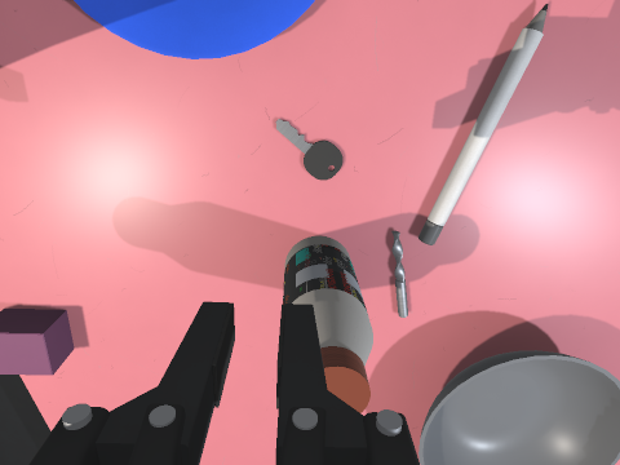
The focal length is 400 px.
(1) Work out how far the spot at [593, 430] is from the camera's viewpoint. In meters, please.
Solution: 0.311
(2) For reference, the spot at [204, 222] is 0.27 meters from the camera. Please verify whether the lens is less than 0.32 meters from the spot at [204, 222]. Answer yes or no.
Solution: Yes.
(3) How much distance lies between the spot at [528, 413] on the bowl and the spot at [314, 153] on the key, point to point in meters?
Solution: 0.279
